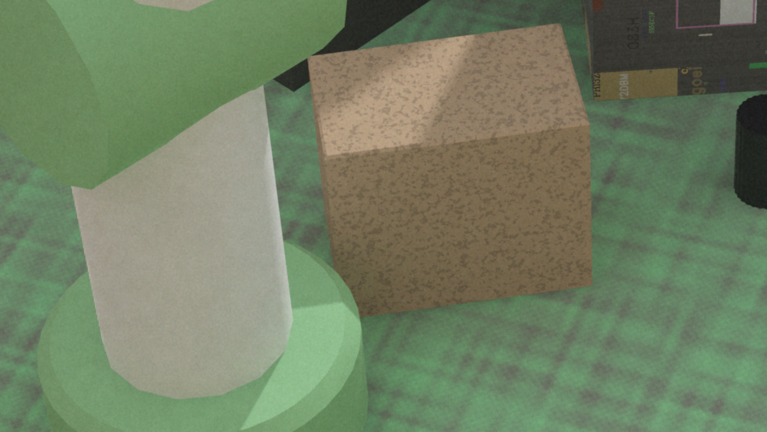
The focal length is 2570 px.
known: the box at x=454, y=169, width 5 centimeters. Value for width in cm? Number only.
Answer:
5
